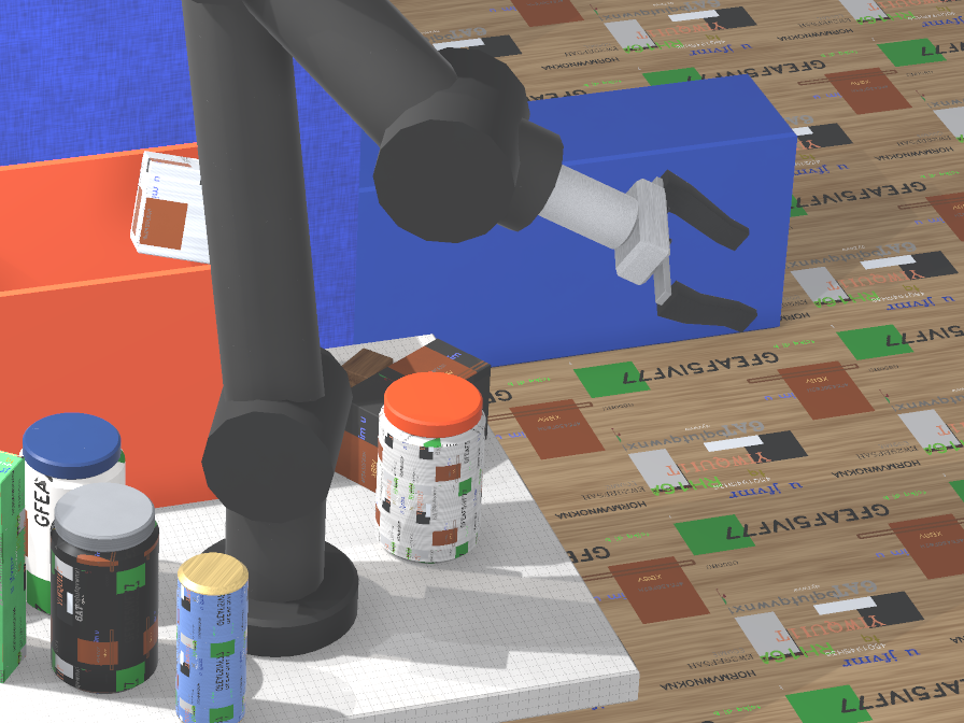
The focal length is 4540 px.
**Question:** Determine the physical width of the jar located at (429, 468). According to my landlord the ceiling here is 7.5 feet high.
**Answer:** Around 0.3 feet.

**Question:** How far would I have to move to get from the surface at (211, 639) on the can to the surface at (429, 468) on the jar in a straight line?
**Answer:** Around 0.9 feet.

